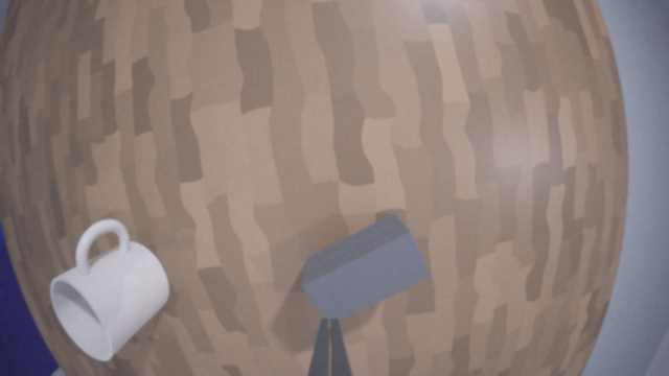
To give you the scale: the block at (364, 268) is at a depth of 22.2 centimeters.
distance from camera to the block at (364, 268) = 22.2 centimeters
